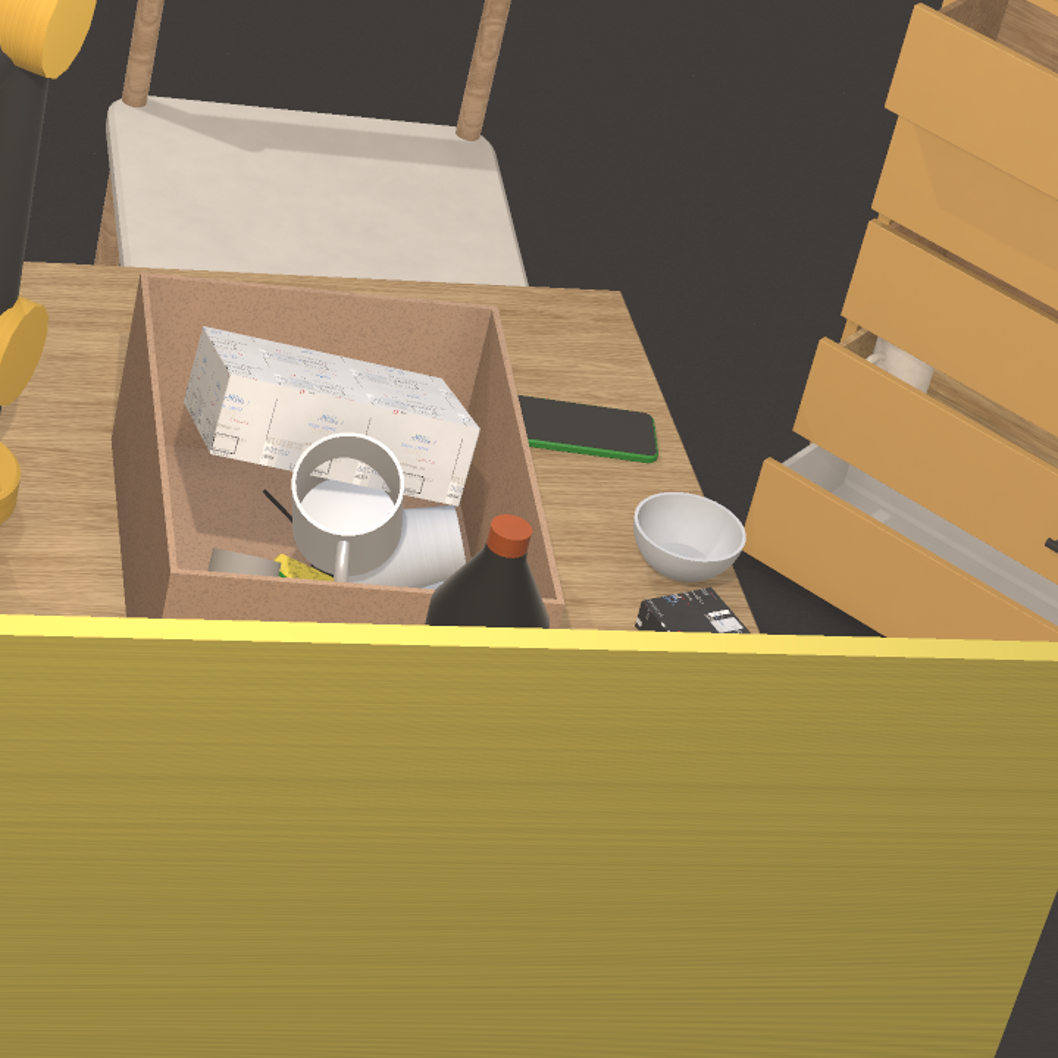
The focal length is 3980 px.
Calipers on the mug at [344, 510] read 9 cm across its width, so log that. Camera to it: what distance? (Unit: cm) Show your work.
Actual span = 9.0 cm (from the question)
Opposite edges: (293, 506), (401, 506)
Span in pixels = 401 − 293 = 108 px
Depth = focal length × actual span ÷ span in pixels = 3980 × 9.0 ÷ 108 = 331.7 cm
